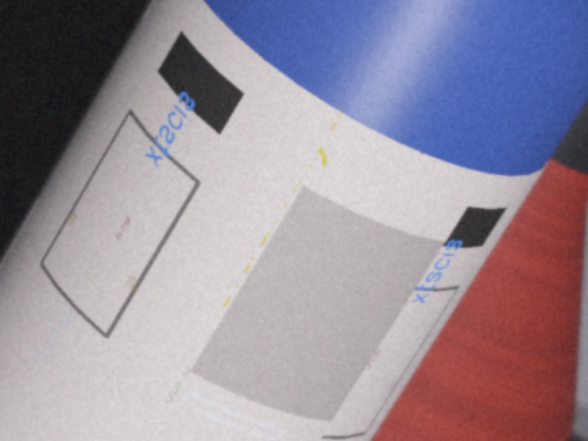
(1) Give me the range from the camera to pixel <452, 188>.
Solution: It's about 46.4 centimeters away.
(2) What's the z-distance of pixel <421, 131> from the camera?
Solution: Close to 45.7 centimeters.
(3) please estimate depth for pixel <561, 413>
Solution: That's 77.8 centimeters.
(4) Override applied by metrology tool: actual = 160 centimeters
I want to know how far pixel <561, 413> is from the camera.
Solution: It's 160 centimeters, as stated.
